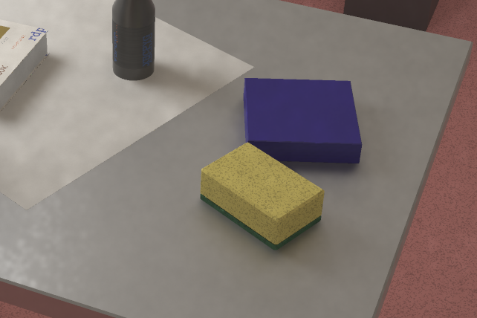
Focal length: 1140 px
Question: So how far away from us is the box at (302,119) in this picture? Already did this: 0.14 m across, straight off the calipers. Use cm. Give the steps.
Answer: Actual span ≈ 14.0 cm (as stated)
Edges: (244, 119), (357, 122)
Span in pixels = √((357 − 244)² + (122 − 119)²) = 113 px
Depth = focal length × actual span ÷ span in pixels = 1140 × 14.0 ÷ 113 = 141.2 cm
